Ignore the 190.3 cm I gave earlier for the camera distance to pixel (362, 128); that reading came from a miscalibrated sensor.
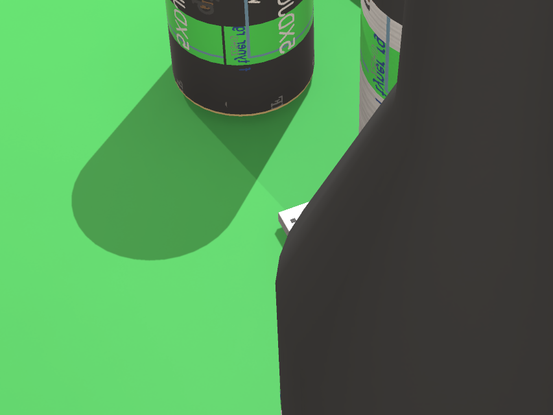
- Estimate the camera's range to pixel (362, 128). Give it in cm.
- Approximately 52.9 cm
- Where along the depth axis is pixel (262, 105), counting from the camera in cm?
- Approximately 60.2 cm
